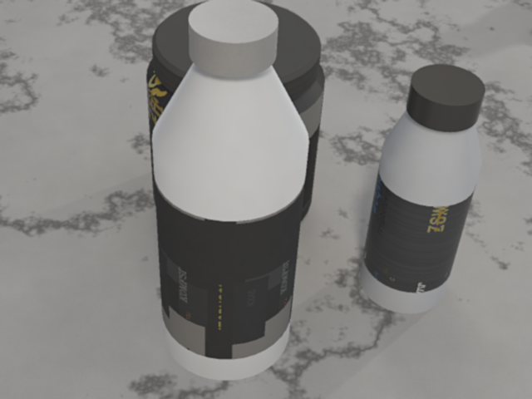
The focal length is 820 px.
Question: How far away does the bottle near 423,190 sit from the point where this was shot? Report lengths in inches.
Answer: 13.5in

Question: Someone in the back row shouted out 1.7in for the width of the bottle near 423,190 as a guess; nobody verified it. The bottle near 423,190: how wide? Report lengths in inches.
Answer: 1.6in

